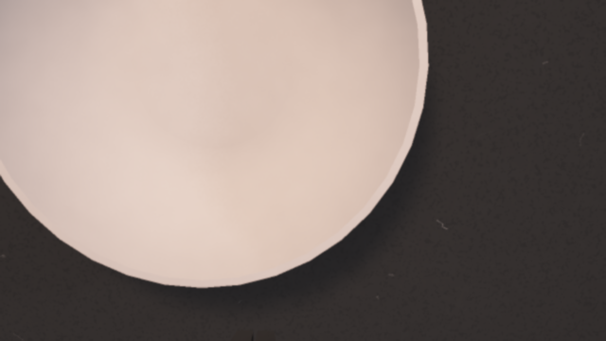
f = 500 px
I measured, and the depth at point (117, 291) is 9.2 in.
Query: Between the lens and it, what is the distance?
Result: 9.2 in
